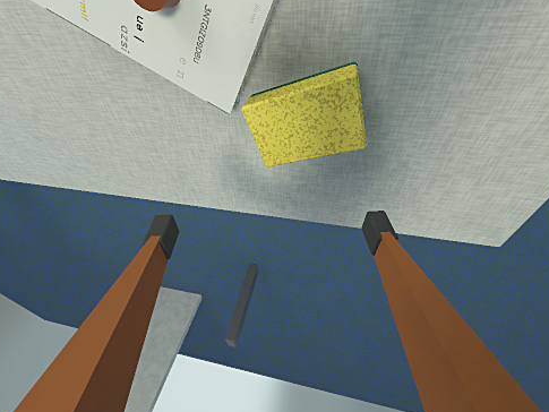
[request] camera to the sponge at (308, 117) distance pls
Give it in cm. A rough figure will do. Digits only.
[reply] 20
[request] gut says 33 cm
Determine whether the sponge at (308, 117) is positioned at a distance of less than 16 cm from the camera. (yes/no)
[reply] No.
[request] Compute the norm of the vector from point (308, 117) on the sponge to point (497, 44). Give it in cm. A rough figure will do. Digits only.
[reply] 13
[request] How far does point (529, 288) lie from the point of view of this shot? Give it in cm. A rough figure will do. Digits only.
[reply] 124
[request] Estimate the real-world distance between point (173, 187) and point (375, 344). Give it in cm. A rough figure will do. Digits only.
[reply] 235
